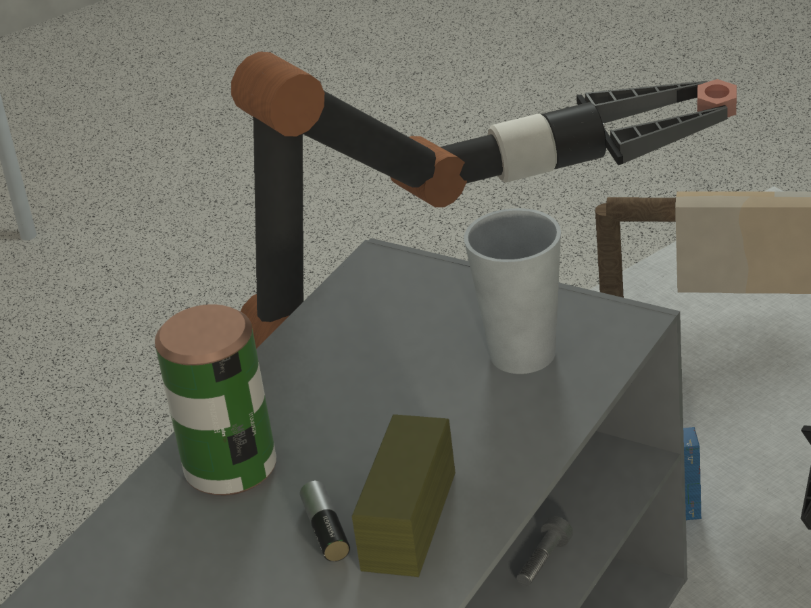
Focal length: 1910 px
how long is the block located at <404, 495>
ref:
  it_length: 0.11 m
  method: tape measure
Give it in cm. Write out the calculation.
Physical size ≈ 11.0 cm (your figure)
There's nothing to calculate: the length is 11.0 cm.
